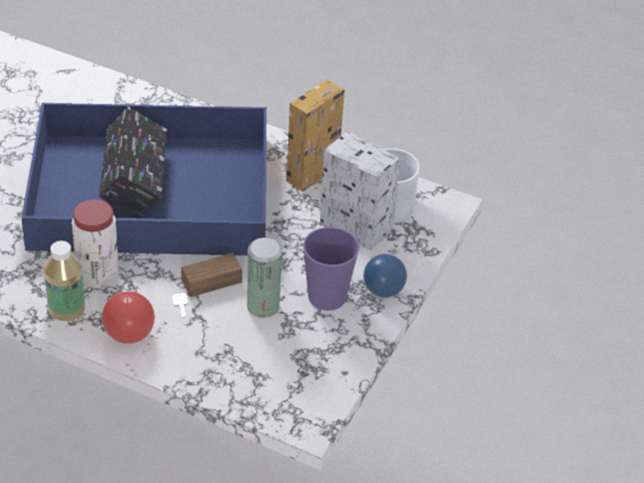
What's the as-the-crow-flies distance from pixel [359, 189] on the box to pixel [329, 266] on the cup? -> 0.18m.
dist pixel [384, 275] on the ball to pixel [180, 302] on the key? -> 0.33m.
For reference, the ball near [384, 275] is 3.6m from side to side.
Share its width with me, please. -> I think there's been a mix-up: it looks like 0.07m, not 3.6m.
